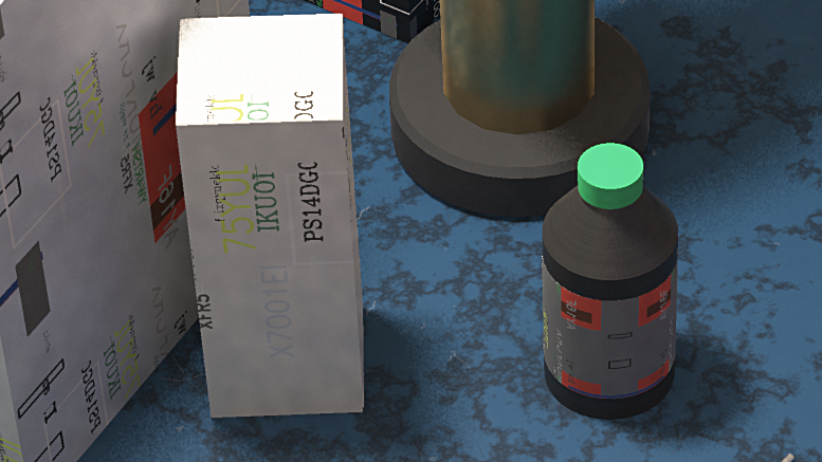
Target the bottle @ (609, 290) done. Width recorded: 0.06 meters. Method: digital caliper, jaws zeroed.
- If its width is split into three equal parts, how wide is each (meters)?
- 0.02 meters.
